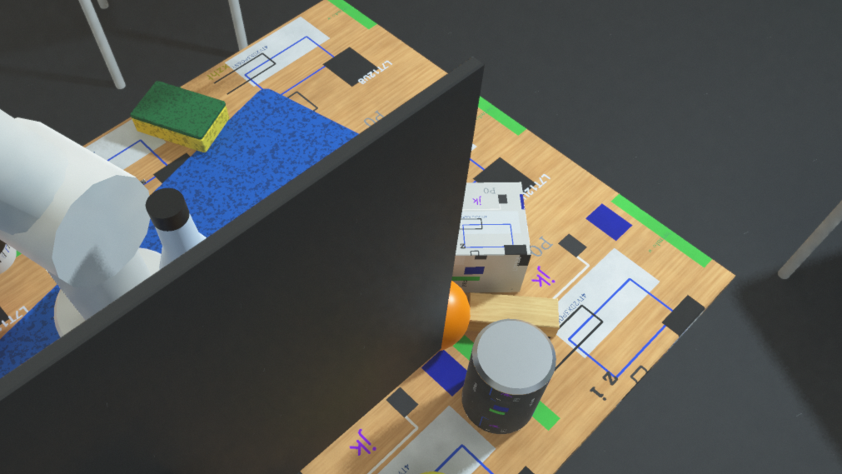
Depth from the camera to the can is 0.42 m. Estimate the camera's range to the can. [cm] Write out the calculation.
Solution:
Distance from the camera: about 42.0 cm (given)
No estimate is needed, so the answer is 42.0 cm.
